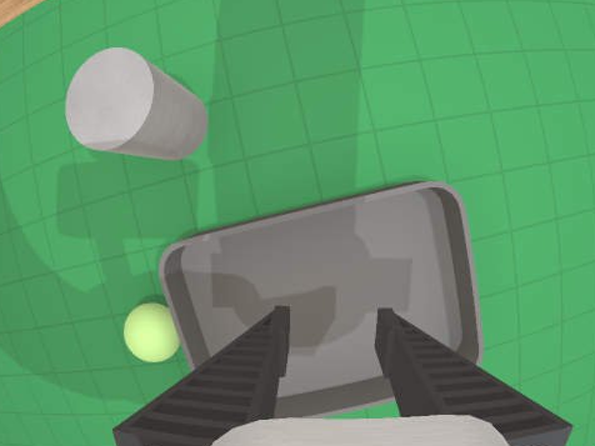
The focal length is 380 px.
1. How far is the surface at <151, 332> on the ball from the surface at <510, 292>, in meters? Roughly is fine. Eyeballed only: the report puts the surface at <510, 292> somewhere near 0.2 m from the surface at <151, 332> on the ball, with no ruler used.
Straight line: 0.22 m.
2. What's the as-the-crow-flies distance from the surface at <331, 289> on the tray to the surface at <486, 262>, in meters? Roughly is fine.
~0.1 m
